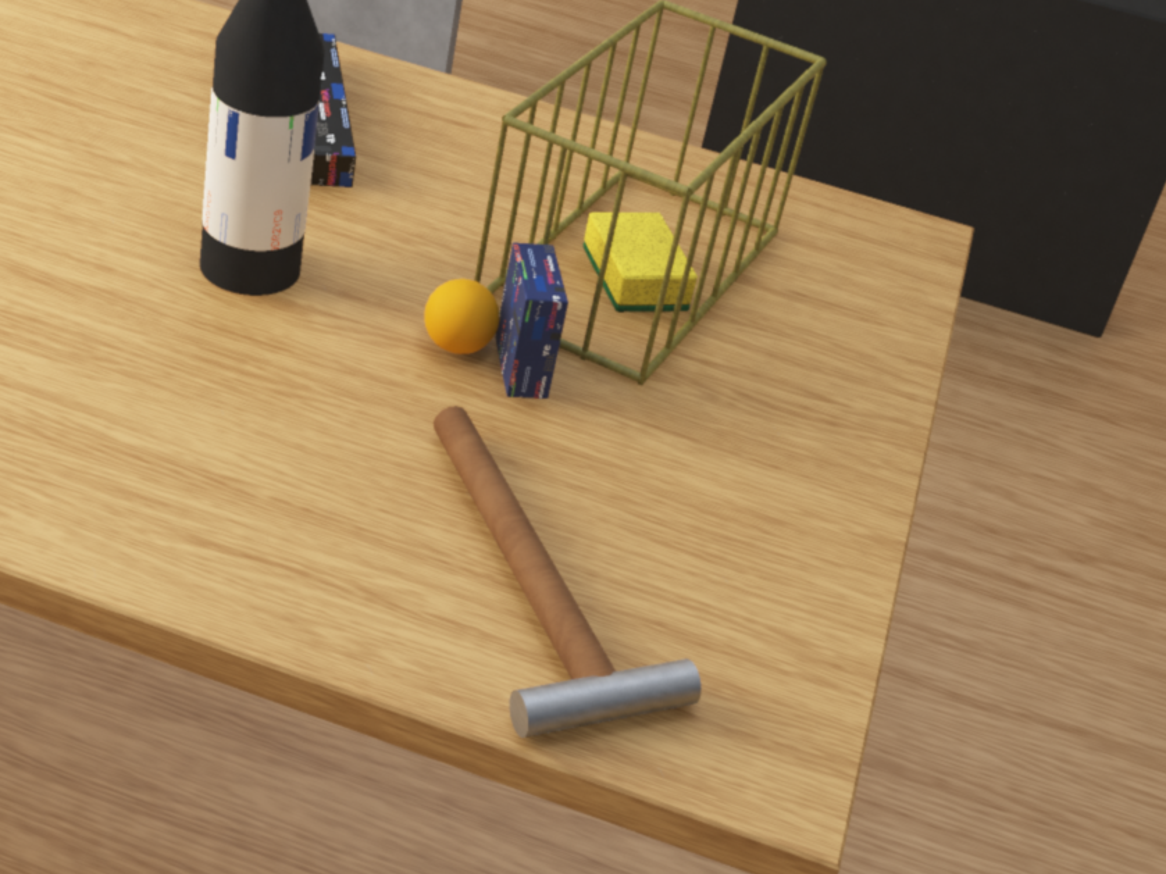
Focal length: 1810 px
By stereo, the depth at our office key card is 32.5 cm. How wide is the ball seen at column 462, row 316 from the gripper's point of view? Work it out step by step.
Distance from the camera ≈ 129.3 cm
Opposite edges: (424, 316), (498, 316)
Apparent span = 498 - 424 = 74 px
True span = distance from the camera · apparent span / focal length = 129.3 · 74 / 1810 = 5.3 cm
